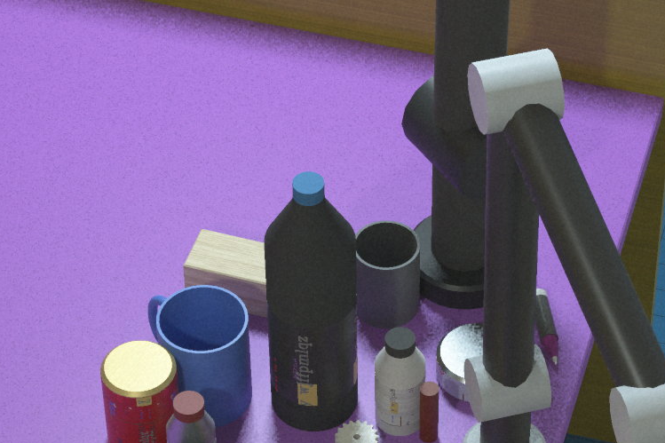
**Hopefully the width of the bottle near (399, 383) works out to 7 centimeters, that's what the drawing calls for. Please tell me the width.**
5 centimeters

